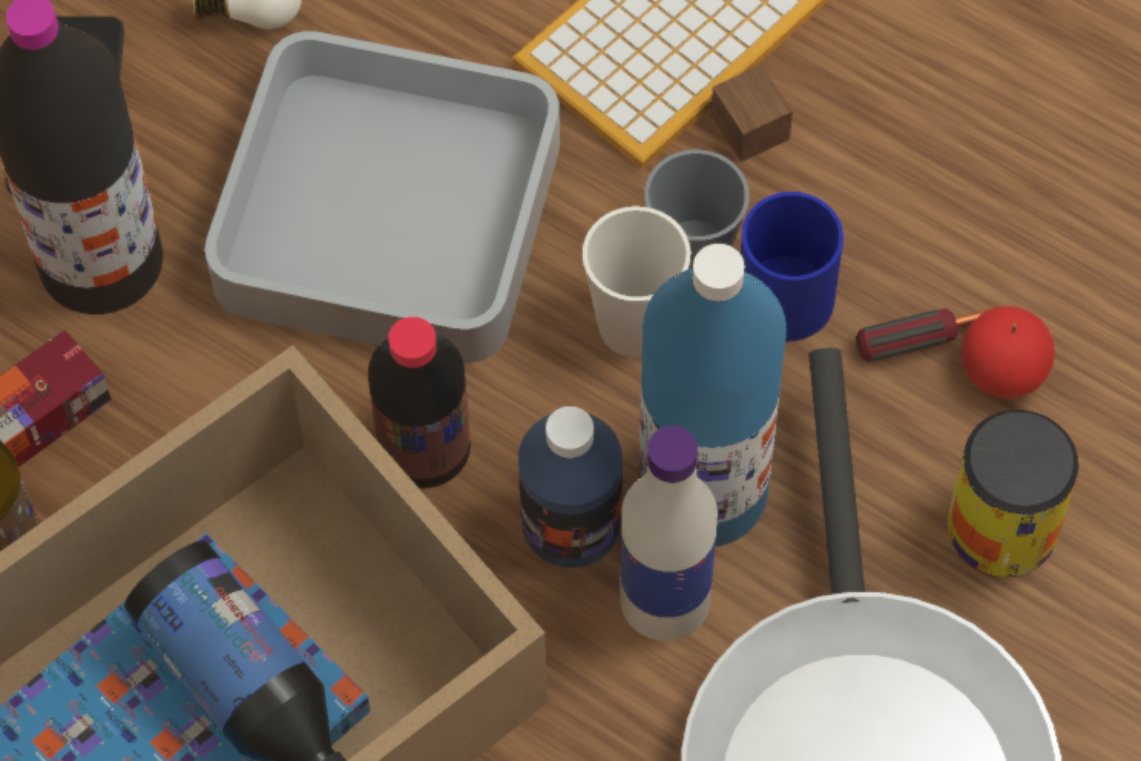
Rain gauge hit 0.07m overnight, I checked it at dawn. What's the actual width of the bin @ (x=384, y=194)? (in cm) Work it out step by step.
Distance ≈ 214.5 cm
Edge pixels: (232, 163), (538, 227)
Size in the image = √((538 − 232)² + (227 − 163)²) = 313 px
Focal length ≈ 3070 px
Real size = distance × size in the image ÷ focal length = 214.5 × 313 ÷ 3070 = 21.9 cm
